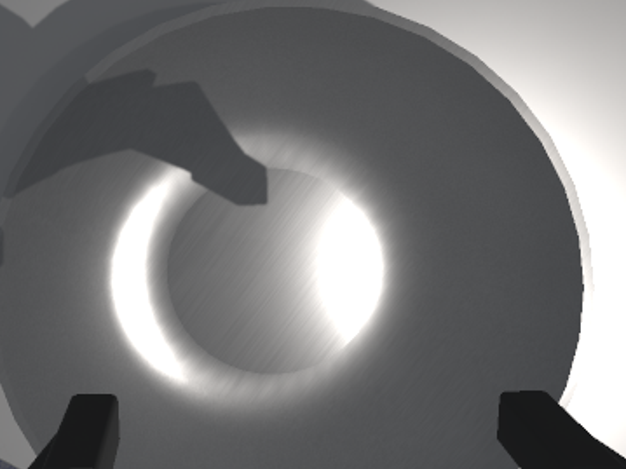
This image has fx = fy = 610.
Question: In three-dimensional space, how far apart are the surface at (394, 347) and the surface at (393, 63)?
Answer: about 4 inches

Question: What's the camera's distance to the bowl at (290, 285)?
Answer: about 8.9 inches

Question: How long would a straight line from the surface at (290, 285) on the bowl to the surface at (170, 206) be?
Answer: about 2 inches

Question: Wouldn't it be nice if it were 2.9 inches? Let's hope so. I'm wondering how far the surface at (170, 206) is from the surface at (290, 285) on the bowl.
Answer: about 2 inches

